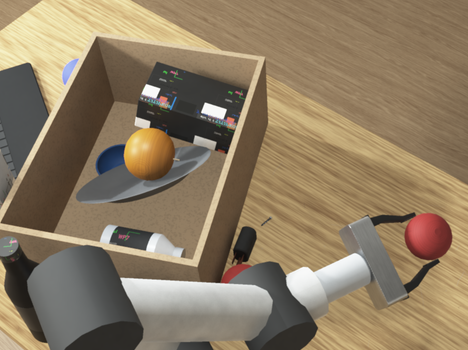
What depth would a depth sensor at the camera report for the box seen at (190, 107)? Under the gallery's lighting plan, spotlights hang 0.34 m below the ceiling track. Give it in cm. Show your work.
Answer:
Actual size ≈ 16.0 cm
Opposite edges: (141, 92), (238, 122)
Size in the image = √((238 − 141)² + (122 − 92)²) = 102 px
Focal length ≈ 790 px
Distance = focal length × actual size ÷ size in the image = 790 × 16.0 ÷ 102 = 123.9 cm
